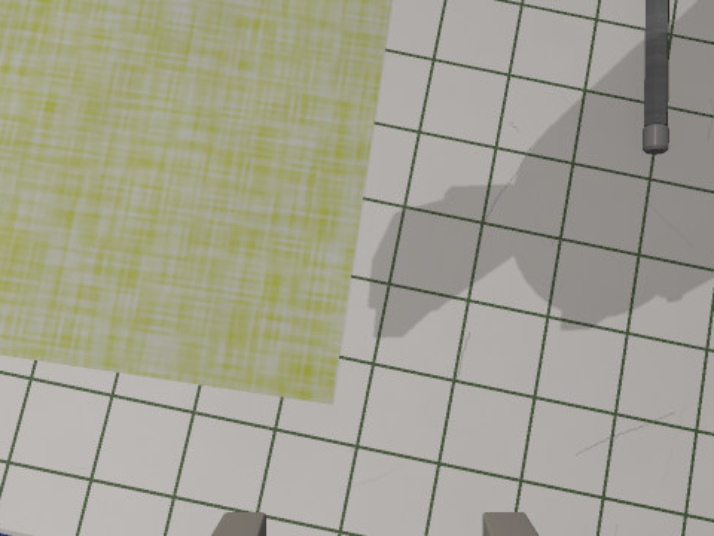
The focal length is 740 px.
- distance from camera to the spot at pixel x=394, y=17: 28 centimetres
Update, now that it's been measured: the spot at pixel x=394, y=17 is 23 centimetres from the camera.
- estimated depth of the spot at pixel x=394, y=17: 23 centimetres
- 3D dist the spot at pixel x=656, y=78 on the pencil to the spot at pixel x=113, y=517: 20 centimetres
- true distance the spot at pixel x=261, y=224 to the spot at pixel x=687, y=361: 13 centimetres
